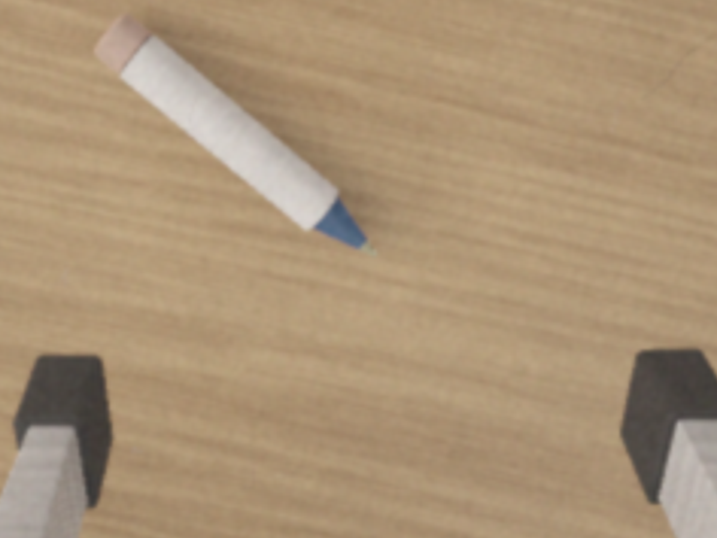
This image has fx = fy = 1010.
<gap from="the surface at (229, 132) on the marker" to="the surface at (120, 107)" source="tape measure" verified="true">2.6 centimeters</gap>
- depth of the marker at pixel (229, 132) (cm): 20
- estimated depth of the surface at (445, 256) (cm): 22.1
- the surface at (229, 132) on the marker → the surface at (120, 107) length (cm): 2.6
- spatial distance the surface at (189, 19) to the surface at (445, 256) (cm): 7.3
